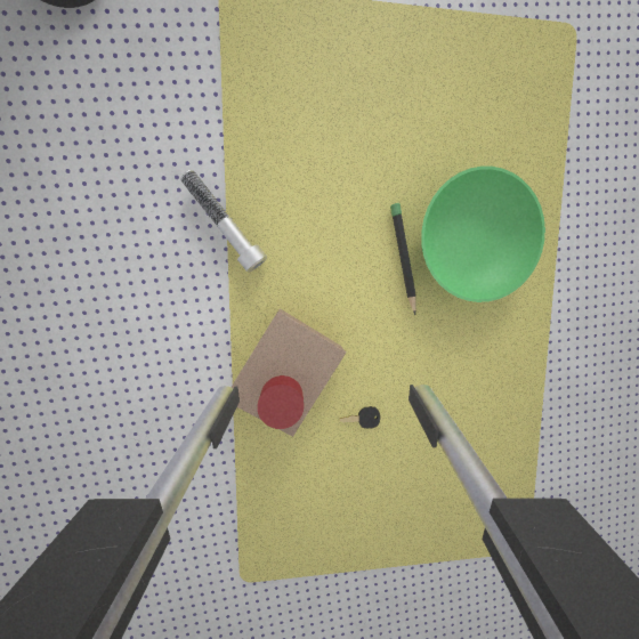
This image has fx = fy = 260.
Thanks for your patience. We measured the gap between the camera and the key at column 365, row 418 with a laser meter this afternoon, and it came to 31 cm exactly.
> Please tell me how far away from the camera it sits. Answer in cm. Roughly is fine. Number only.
31
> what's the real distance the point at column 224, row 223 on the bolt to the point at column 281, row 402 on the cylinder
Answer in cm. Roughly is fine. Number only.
18
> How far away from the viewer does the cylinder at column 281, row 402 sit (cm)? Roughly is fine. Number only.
24
